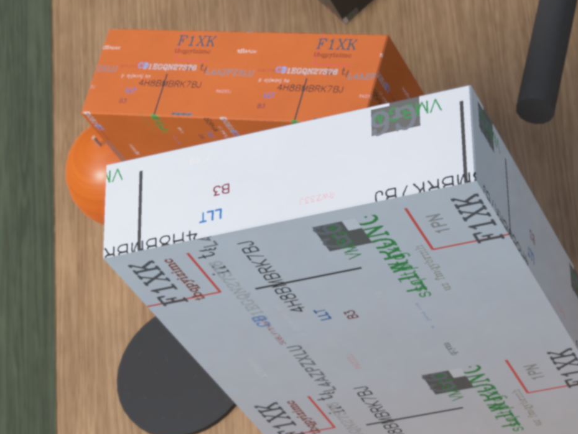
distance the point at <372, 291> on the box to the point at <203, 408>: 28.9 cm
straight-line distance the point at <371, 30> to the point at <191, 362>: 25.4 cm
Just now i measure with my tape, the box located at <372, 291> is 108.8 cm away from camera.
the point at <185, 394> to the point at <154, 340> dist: 4.3 cm
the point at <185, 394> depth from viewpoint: 133.7 cm
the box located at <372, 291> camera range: 108.8 cm
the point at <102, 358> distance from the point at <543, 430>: 28.9 cm
